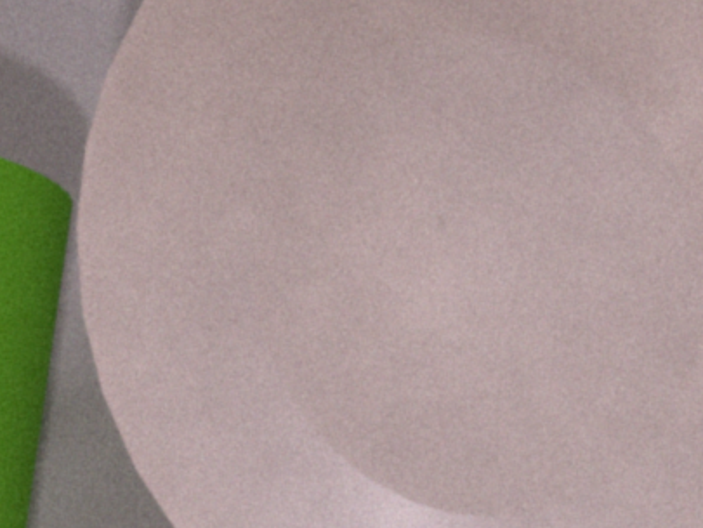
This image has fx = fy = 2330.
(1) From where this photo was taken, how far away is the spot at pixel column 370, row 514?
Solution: approx. 443 mm
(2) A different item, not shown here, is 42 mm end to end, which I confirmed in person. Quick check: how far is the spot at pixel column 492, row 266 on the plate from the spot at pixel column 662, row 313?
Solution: approx. 38 mm
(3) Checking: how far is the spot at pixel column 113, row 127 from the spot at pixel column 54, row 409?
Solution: approx. 152 mm
